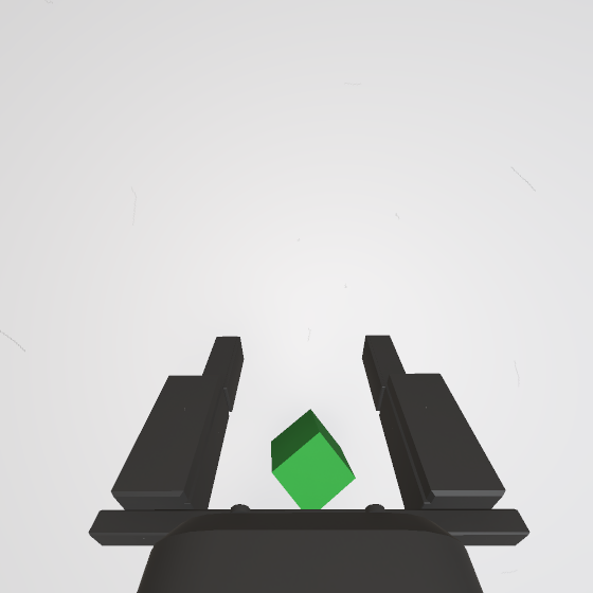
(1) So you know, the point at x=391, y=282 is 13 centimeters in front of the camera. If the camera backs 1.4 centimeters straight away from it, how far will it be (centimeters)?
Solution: That would be 14.4 centimeters.
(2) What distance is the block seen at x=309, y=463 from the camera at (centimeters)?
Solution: That's 10.2 centimeters.
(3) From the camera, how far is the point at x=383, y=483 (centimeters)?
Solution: That's 12.7 centimeters.
